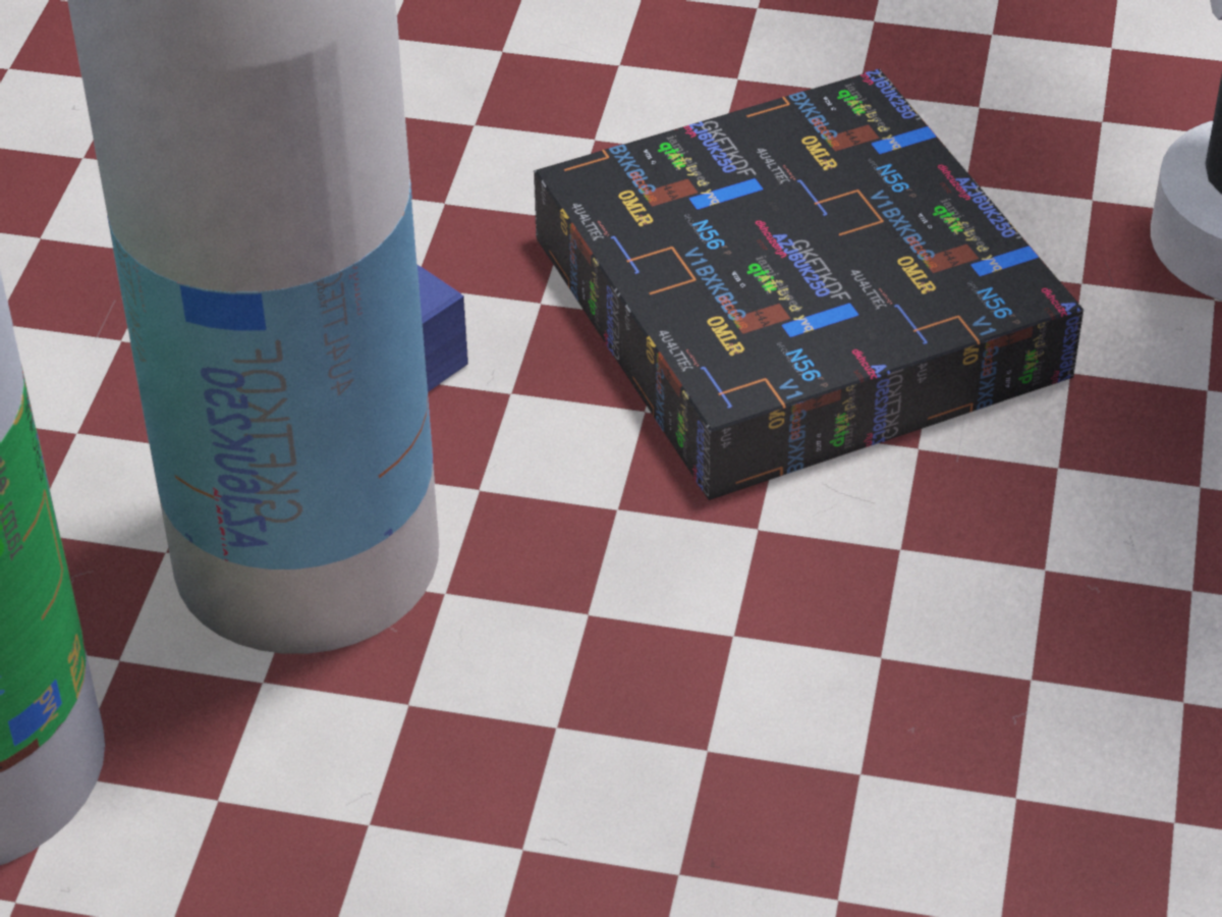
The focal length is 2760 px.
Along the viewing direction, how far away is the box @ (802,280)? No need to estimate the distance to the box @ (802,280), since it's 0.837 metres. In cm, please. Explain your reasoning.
Distance = 83.7 cm (your figure)
No estimate is needed, so the answer is 83.7 cm.
